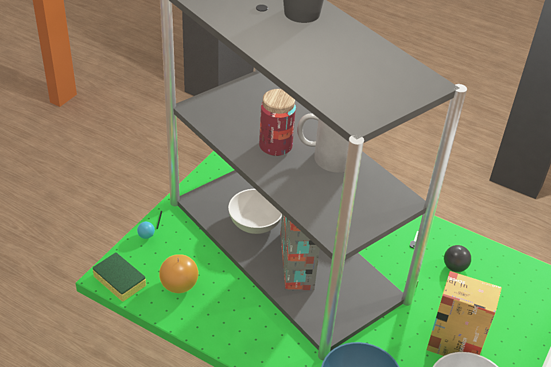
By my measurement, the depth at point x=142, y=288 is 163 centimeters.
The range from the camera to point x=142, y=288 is 163 centimeters.
